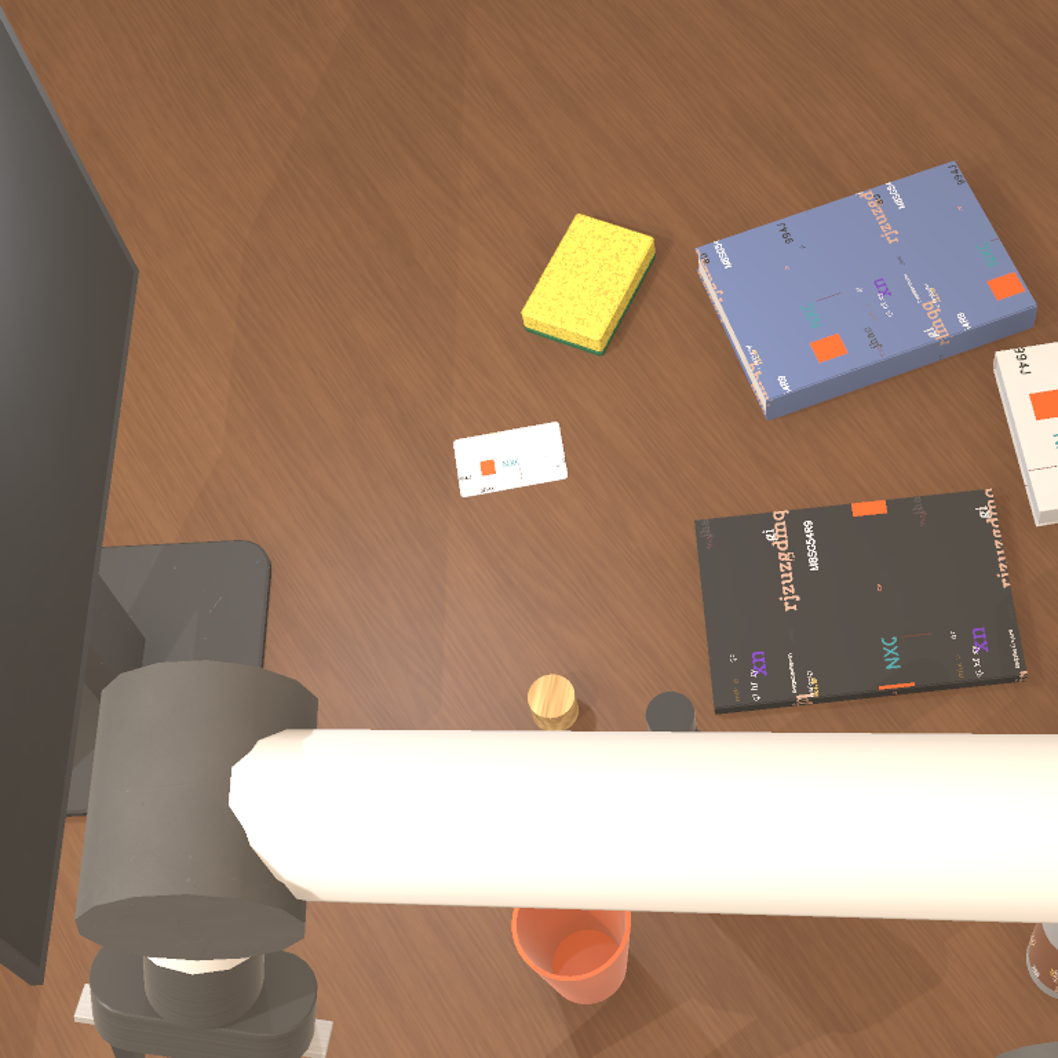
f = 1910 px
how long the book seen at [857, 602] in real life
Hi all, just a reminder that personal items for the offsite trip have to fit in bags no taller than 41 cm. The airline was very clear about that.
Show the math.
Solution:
Depth ≈ 144.1 cm
Edges: (704, 617), (1008, 584)
Size in pixels = √((1008 − 704)² + (617 − 584)²) = 306 px
Actual size = depth × size in pixels / focal length = 144.1 × 306 / 1910 = 23.1 cm
